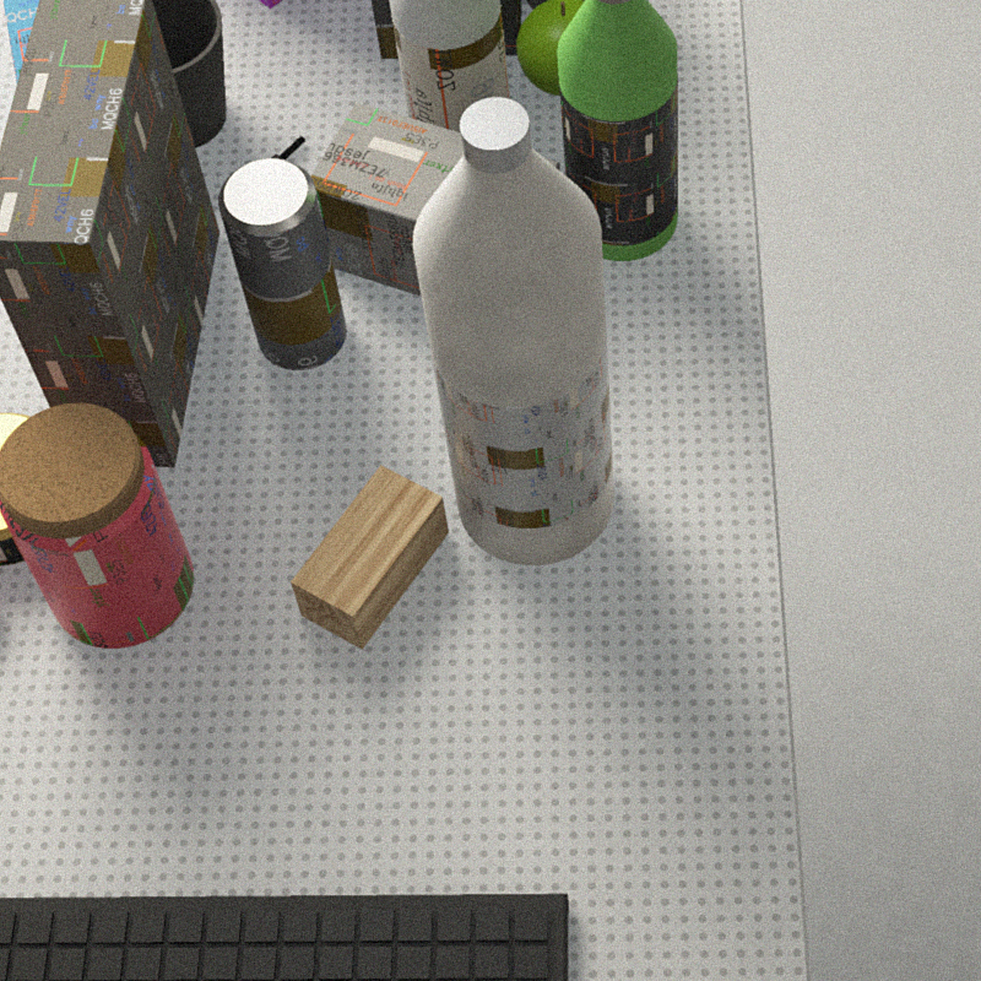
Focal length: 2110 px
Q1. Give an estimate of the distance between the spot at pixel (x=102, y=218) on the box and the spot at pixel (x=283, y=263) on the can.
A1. About 125 millimetres.

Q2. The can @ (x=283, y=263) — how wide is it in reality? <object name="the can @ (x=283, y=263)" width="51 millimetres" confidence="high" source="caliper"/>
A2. 51 millimetres.

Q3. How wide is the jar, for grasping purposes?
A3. About 76 millimetres.

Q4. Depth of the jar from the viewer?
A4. About 1037 millimetres.

